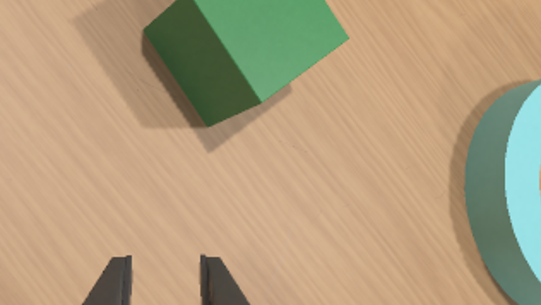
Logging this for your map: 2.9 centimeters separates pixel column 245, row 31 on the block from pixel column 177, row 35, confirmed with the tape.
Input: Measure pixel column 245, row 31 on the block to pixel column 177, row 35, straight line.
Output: I'll go with the given 2.9 centimeters.
